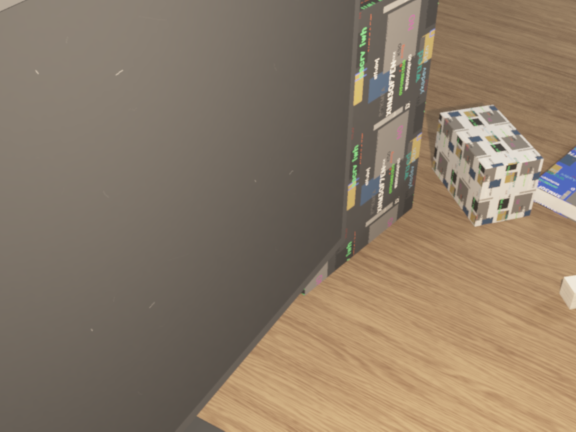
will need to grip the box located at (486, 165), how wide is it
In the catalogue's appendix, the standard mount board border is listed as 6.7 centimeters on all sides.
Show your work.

Distance from the camera ≈ 90.9 cm
Endpoints: (449, 190), (522, 136)
Span in the image = sqrt((522 - 449)^2 + (190 - 136)^2) = 91 px
Focal length ≈ 780 px
Physical span = distance from the camera * span in the image / focal length = 90.9 * 91 / 780 = 10.6 cm
